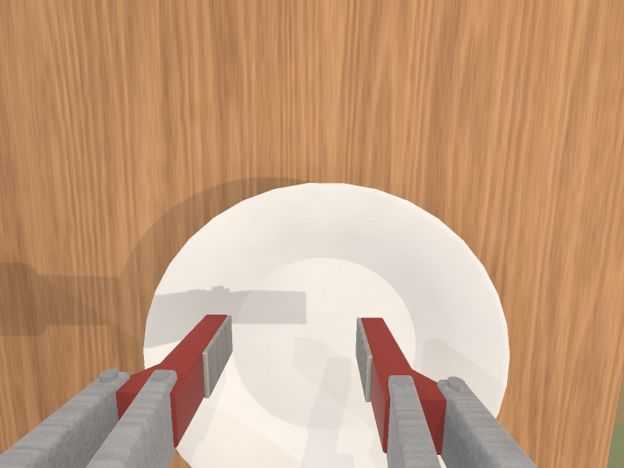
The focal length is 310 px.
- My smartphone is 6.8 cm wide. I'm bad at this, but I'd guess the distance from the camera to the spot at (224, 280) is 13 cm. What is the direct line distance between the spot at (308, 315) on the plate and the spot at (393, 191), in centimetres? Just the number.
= 7.8
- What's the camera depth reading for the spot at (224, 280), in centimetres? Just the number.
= 15.6
